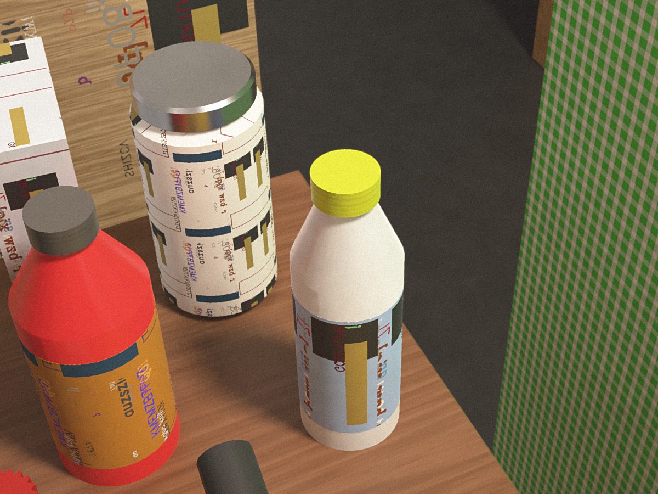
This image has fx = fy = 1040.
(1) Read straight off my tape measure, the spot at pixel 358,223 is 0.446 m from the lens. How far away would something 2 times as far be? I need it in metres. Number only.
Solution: 0.892
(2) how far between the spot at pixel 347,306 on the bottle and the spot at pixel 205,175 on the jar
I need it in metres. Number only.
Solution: 0.115
